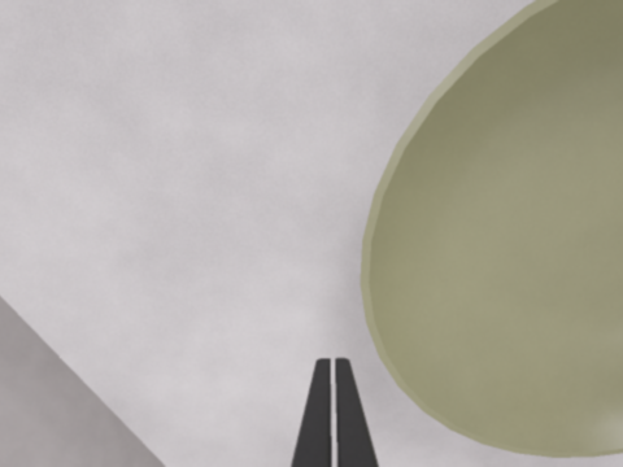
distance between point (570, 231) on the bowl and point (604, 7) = 85 mm
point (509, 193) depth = 180 mm
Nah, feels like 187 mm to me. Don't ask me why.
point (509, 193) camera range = 180 mm
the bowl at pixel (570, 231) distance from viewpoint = 187 mm
